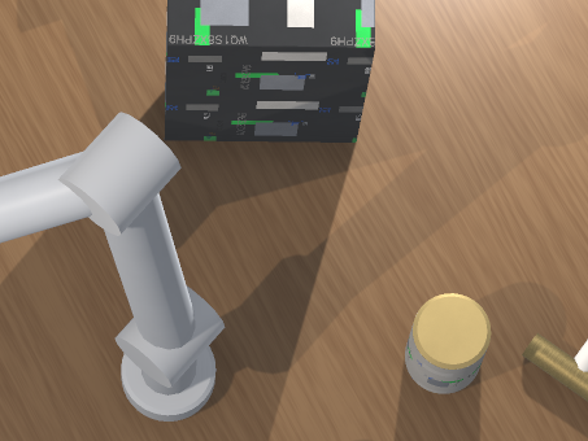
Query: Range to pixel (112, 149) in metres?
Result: Approximately 2.92 meters.
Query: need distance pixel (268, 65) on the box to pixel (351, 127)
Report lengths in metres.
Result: Estimated: 0.21 meters.
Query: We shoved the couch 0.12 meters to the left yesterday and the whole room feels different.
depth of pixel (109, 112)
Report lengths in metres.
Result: Roughly 3.54 meters.
